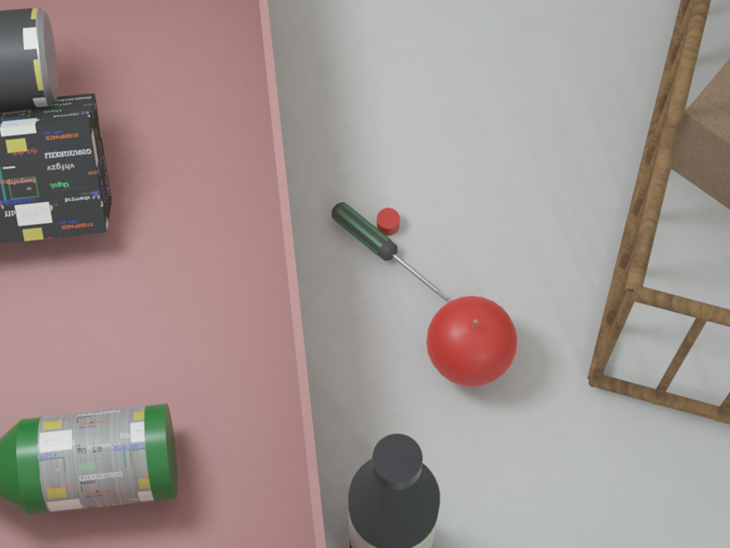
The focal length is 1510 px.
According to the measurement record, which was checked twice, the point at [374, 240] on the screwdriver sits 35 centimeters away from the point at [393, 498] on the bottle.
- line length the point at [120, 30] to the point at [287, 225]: 34 centimeters
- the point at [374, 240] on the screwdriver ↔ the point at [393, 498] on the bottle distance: 35 centimeters
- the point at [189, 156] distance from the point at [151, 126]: 5 centimeters
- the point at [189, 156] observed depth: 139 centimeters
